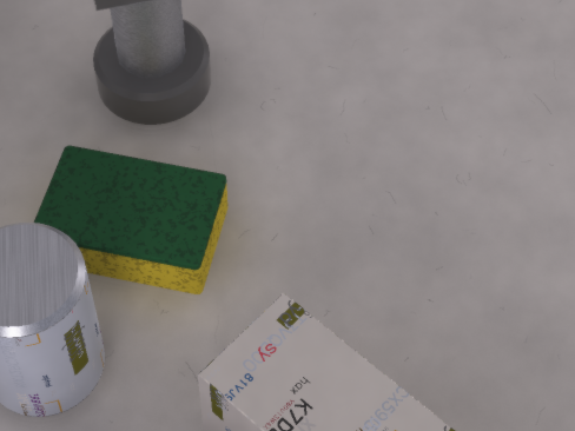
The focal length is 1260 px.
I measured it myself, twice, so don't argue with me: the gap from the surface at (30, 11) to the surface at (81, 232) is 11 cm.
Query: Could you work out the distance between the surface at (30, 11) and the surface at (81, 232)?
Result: 11 cm.
